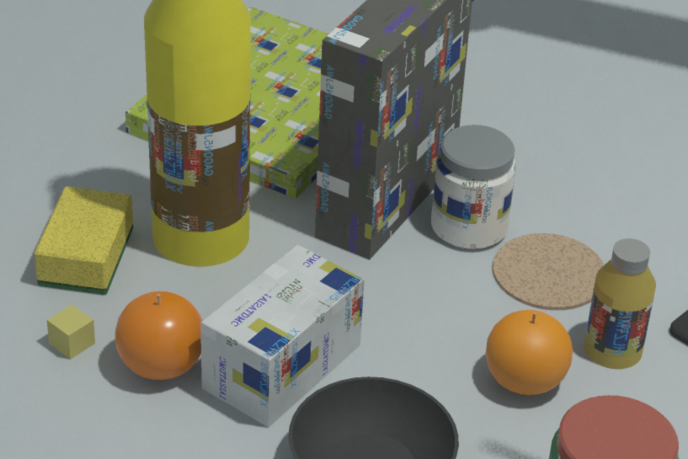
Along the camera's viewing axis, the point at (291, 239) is 1.576 m out.
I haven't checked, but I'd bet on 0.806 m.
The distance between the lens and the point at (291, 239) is 1.576 m.
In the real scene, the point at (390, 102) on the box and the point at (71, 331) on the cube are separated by 0.329 m, point to point.
